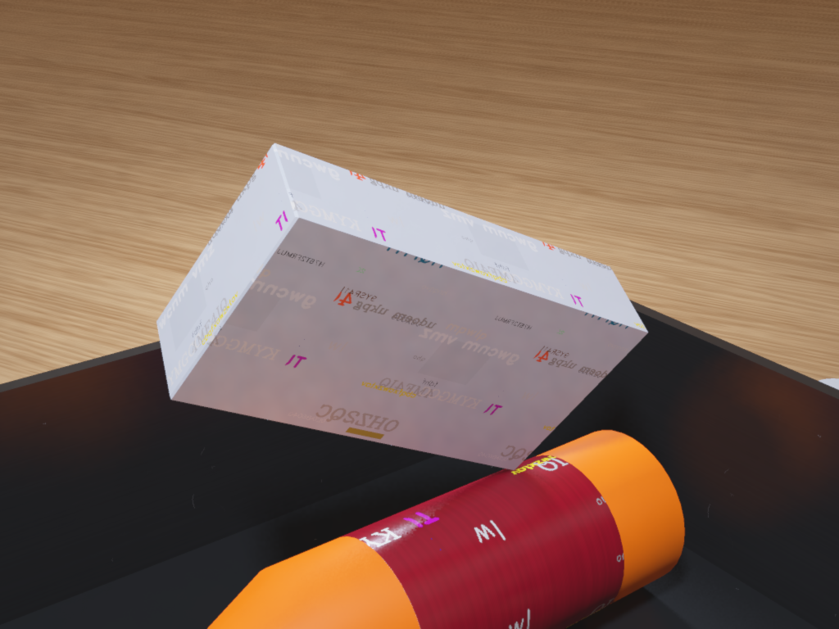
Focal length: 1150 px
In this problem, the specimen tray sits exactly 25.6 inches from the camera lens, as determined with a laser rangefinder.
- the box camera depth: 16.7 inches.
